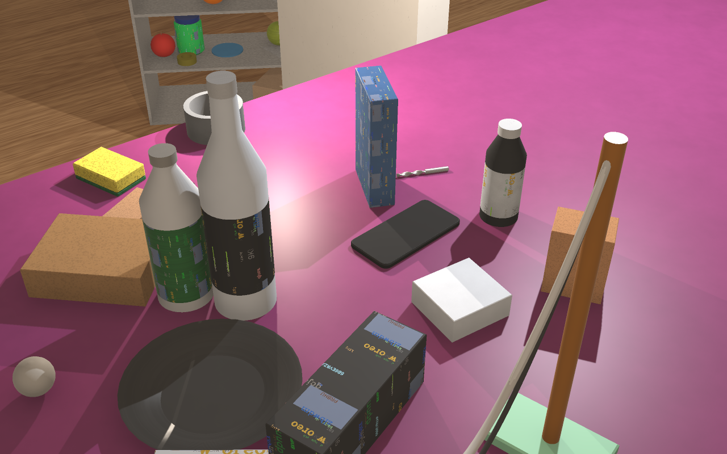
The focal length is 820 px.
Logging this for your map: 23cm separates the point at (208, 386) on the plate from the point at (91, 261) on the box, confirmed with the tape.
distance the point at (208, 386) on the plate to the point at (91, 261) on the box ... 23cm.
